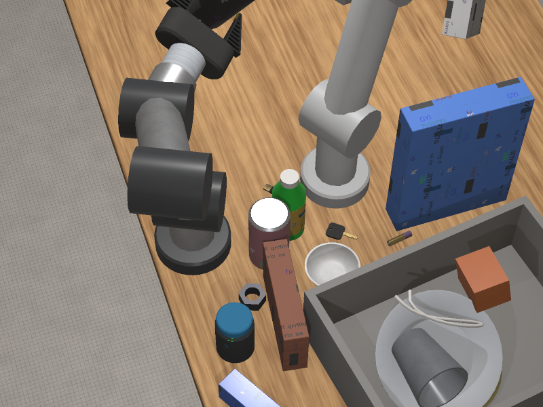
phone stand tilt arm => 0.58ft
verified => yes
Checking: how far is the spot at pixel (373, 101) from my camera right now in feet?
Close to 7.2ft.
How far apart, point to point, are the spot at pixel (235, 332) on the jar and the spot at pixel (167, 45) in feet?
approx 1.6ft
